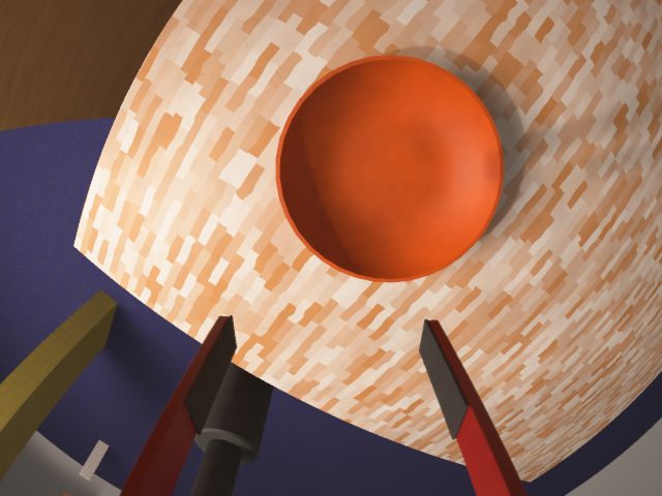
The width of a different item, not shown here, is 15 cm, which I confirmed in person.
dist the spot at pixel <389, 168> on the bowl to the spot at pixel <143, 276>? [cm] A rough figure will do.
25 cm
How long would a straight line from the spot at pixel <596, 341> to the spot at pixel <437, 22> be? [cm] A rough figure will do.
40 cm
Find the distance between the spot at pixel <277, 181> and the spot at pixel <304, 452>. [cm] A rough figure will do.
200 cm
